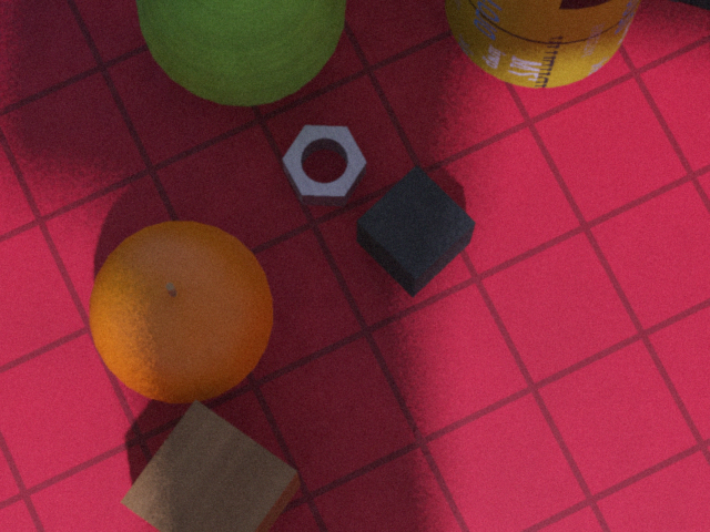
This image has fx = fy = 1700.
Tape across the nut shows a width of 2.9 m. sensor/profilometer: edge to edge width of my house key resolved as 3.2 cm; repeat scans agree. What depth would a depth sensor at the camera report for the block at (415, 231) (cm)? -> 57.7 cm.
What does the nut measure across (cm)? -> About 2.9 cm, going by the photo. Is 2.9 m a typo?
